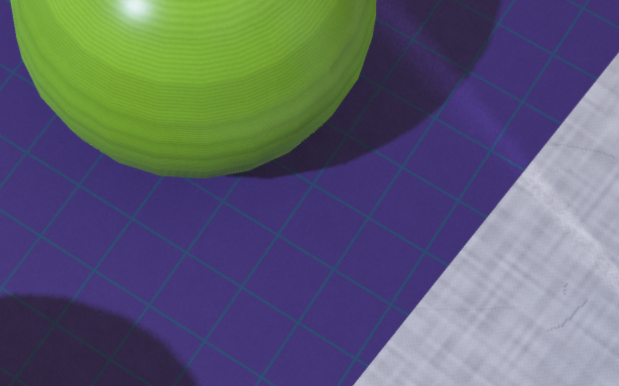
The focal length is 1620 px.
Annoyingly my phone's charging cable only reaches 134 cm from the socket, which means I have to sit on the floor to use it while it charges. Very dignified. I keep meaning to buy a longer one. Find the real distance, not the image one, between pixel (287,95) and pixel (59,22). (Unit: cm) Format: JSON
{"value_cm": 4.4}
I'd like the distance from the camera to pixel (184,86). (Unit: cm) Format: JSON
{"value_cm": 29}
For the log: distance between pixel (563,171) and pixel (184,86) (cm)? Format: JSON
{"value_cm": 9.5}
